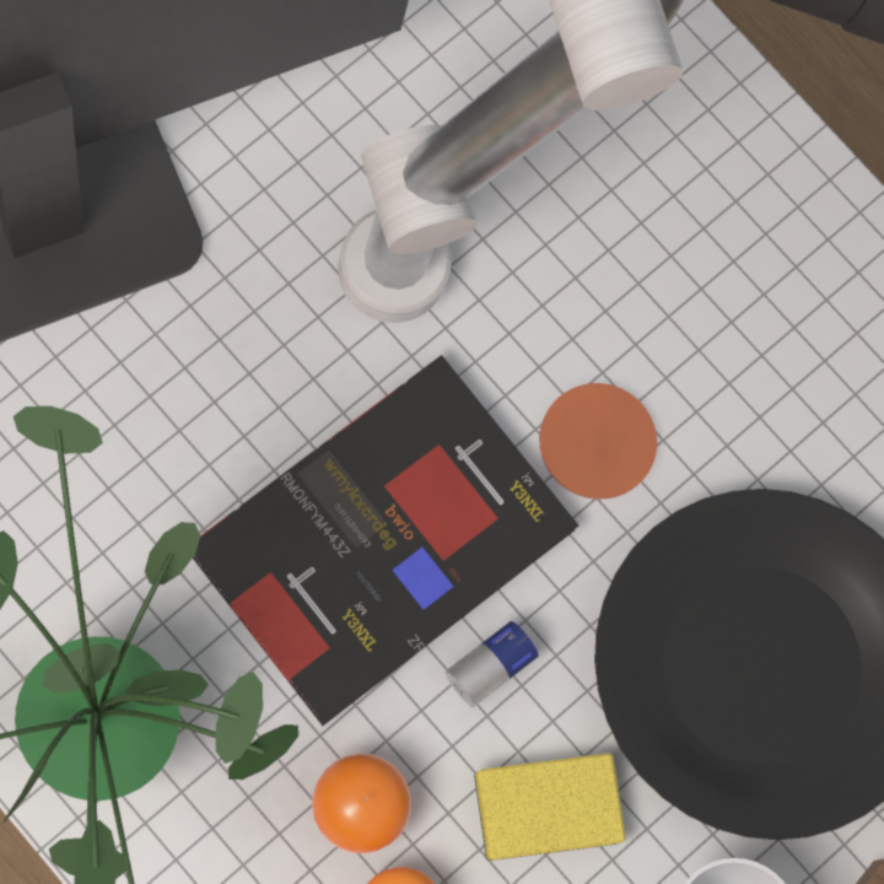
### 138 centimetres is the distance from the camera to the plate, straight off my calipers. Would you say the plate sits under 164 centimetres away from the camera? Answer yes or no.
yes

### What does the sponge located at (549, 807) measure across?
5 centimetres wide.

